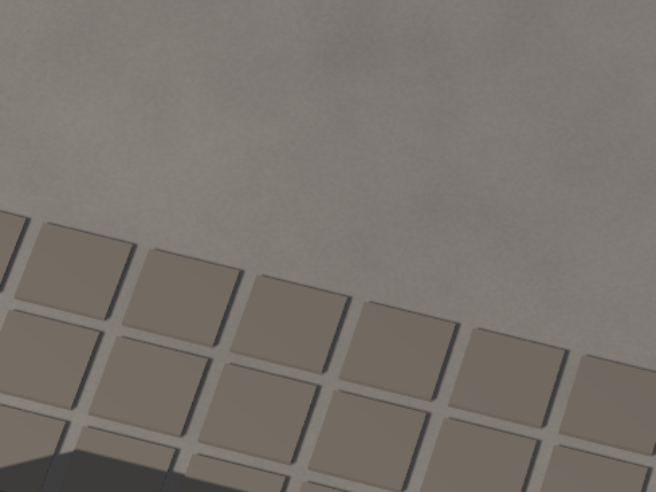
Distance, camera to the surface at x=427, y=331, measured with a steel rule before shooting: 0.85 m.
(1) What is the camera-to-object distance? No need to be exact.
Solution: 0.85 m
